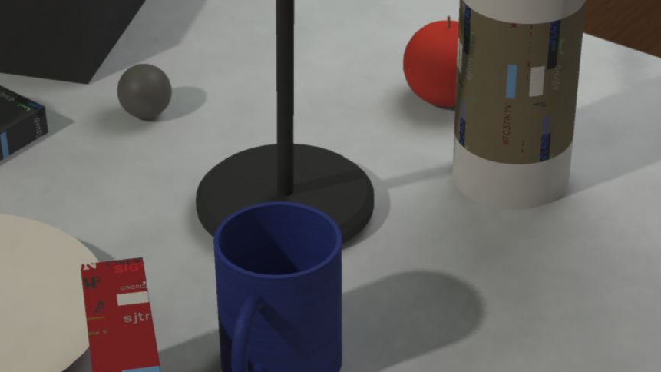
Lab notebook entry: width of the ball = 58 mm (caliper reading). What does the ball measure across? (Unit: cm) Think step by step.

True size = 5.8 cm (your figure)
Answer: 5.8 cm
